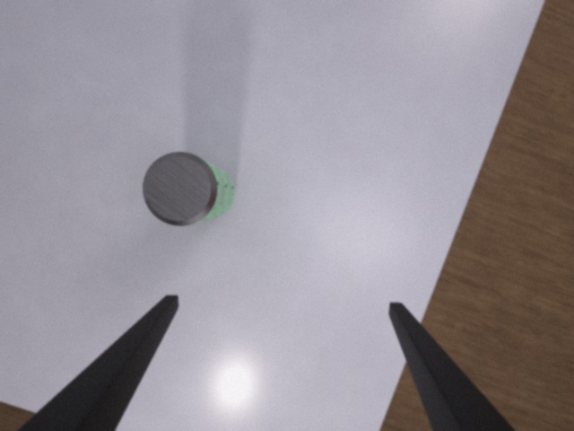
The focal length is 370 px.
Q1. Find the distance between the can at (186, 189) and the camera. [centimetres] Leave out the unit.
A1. 26

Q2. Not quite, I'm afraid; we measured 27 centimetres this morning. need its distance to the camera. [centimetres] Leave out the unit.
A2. 27

